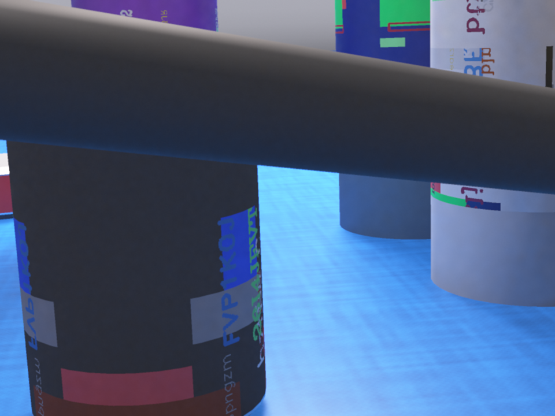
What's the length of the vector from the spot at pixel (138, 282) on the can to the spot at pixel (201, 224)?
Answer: 0.023 m
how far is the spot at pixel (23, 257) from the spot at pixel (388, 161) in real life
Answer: 0.133 m
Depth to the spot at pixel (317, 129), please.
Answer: 0.149 m
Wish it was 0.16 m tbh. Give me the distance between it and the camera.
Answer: 0.149 m
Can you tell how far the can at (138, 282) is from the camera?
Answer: 0.238 m
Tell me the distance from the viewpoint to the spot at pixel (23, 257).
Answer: 0.252 m
